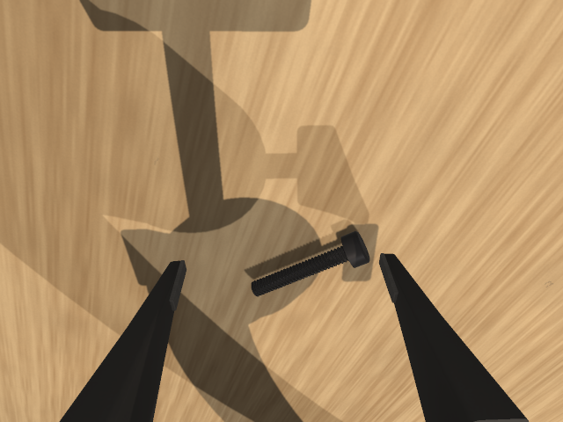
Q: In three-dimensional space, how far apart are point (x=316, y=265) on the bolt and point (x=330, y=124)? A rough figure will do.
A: Around 6 cm
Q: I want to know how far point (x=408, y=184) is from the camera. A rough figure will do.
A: Around 16 cm
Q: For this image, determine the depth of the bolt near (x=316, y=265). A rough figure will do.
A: Around 17 cm
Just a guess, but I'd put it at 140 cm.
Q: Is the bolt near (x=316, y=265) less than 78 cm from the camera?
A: Yes
